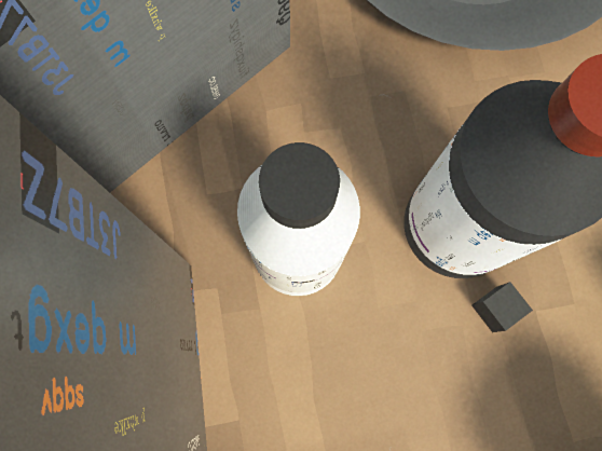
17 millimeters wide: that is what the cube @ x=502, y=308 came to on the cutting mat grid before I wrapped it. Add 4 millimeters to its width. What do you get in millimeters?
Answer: 21
